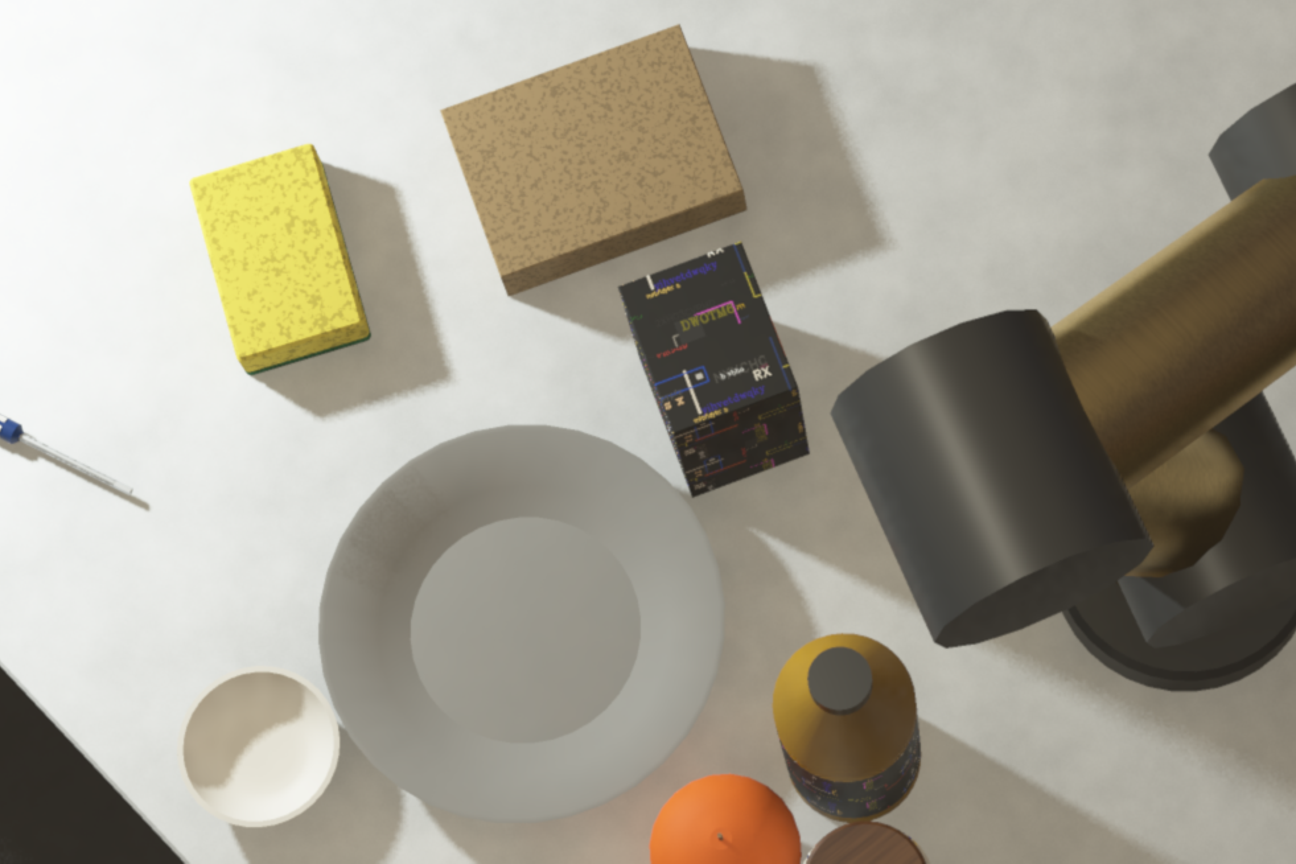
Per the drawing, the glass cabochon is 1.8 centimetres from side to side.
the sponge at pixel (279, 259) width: 7 centimetres
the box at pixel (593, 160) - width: 13 centimetres
